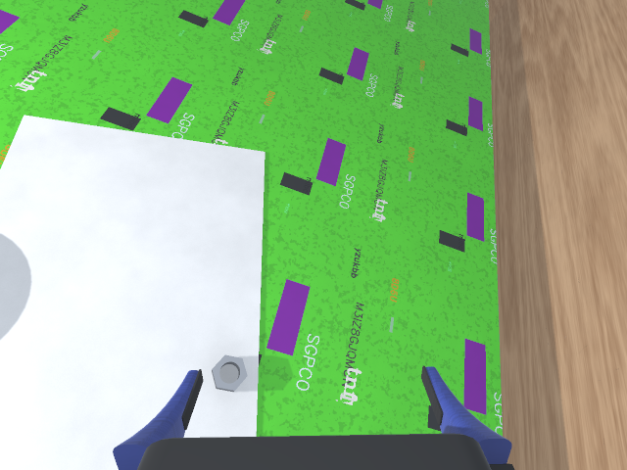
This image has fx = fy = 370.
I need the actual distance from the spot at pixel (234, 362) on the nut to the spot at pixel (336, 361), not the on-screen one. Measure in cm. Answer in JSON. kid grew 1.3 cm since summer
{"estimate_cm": 9.7}
